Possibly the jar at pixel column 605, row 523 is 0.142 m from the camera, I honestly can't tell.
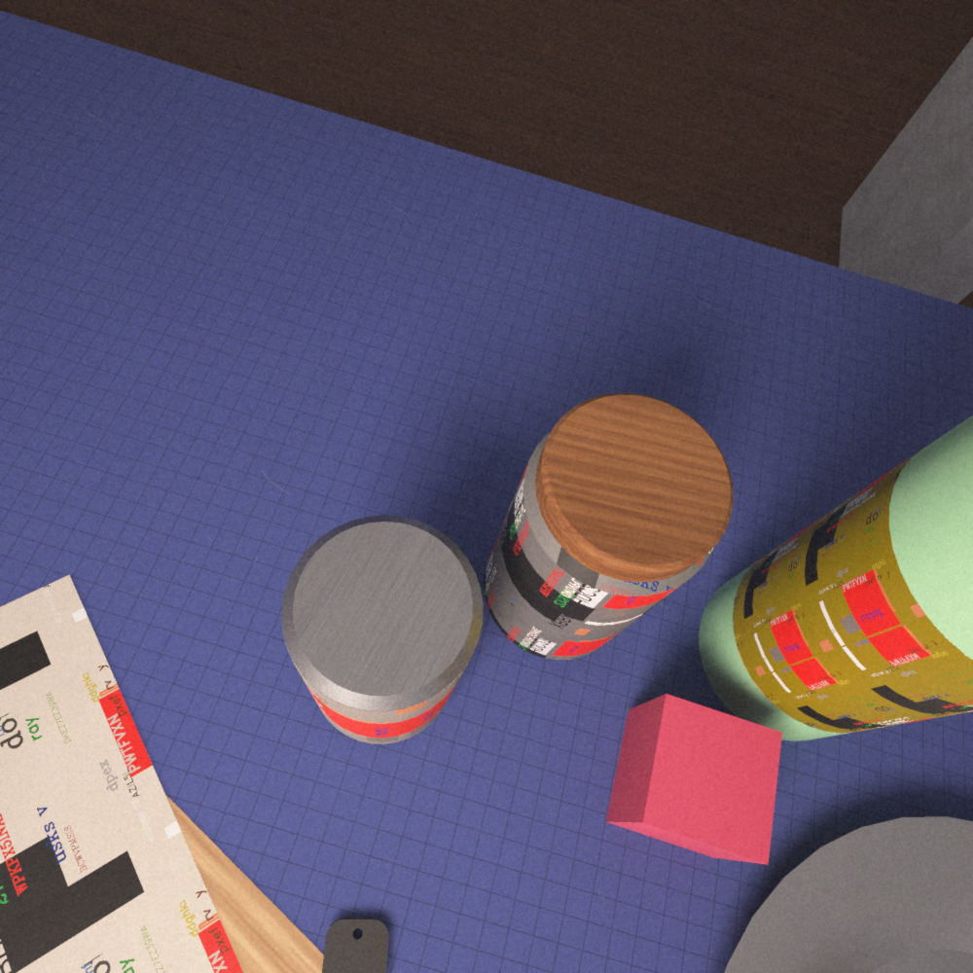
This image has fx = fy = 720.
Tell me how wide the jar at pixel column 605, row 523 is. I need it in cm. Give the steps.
Depth ≈ 25.7 cm
Edges: (521, 478), (684, 582)
Apparent span = sqrt((684 - 521)^2 + (582 - 478)^2) = 193 px
True span = depth * apparent span / focal length = 25.7 * 193 / 720 = 6.9 cm
